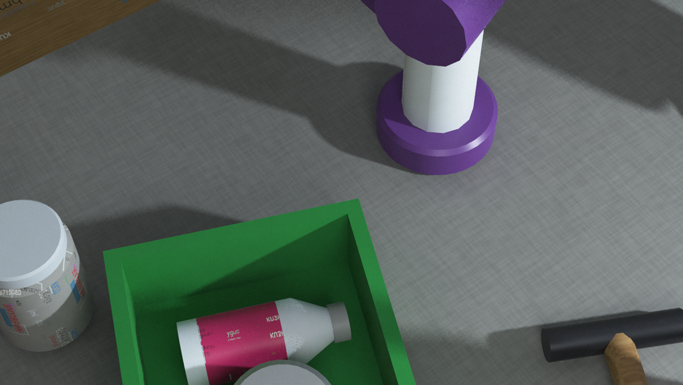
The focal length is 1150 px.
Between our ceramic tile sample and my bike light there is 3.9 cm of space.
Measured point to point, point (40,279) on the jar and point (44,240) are 2.9 cm apart.
